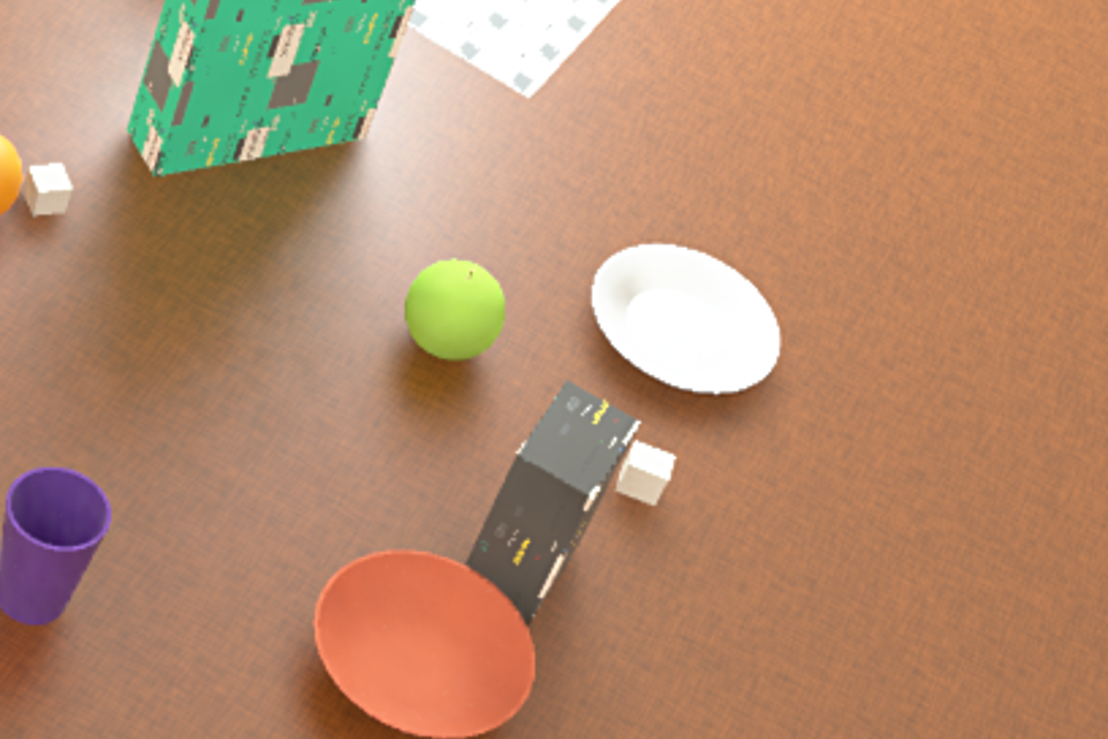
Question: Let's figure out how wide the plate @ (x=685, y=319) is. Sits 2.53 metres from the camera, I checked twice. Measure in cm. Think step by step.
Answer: Distance = 253.0 cm, as given
Opposite edges: (597, 274), (772, 362)
Size in pixels = √((772 − 597)² + (362 − 274)²) = 196 px
Focal length ≈ 2990 px
Physical size = distance × size in pixels / focal length = 253.0 × 196 / 2990 = 16.6 cm
